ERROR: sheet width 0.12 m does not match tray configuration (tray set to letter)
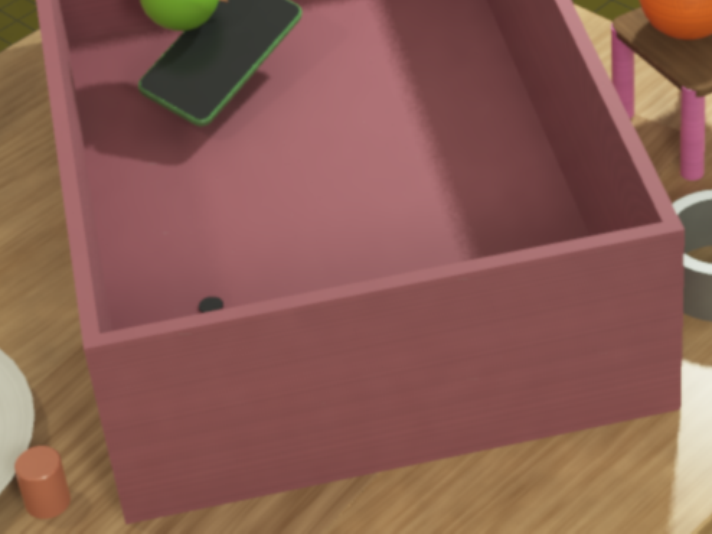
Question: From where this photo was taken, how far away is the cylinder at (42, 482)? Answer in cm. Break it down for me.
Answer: True span ≈ 5.0 cm
Endpoints: (33, 448), (52, 516)
Span in pixels = sqrt((52 - 33)^2 + (516 - 448)^2) = 71 px
Focal length ≈ 2080 px
Depth = focal length * true span / span in pixels = 2080 * 5.0 / 71 = 146.5 cm
